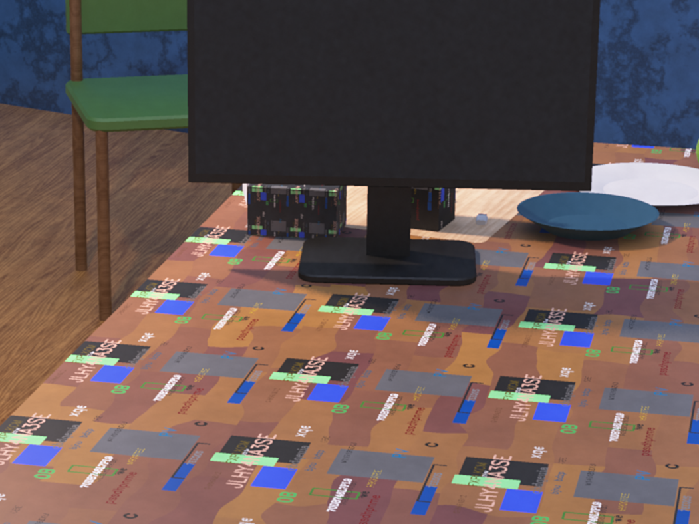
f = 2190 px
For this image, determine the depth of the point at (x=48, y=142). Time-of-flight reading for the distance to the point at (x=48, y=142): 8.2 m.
8.2 m
